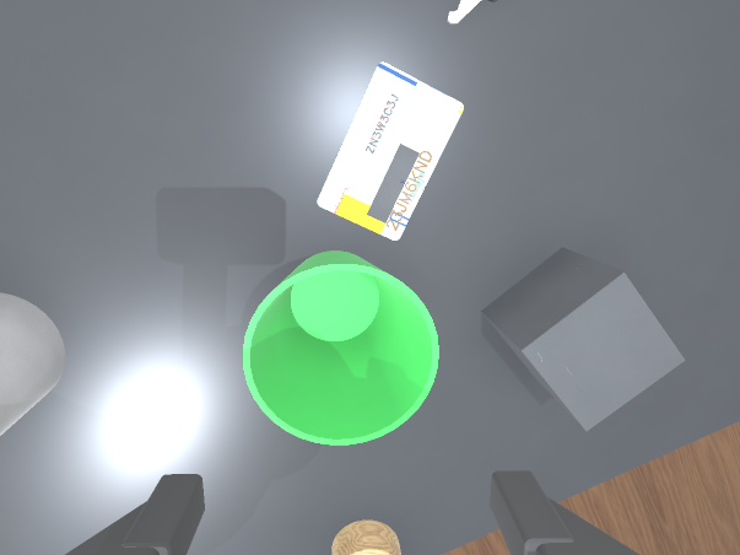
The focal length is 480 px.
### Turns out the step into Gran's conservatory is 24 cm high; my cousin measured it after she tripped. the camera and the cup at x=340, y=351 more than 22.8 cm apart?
Yep

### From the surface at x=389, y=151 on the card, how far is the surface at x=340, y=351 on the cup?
12 cm

